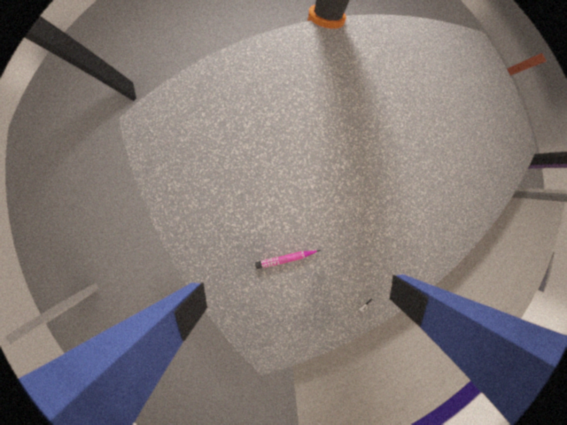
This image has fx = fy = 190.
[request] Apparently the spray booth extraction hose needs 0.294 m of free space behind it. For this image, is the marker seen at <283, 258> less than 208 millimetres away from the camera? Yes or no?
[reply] No.
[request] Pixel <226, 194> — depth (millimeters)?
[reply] 327 millimetres.
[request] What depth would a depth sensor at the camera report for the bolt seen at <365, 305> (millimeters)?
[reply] 350 millimetres.
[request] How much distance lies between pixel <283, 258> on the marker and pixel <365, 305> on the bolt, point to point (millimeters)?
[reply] 205 millimetres.
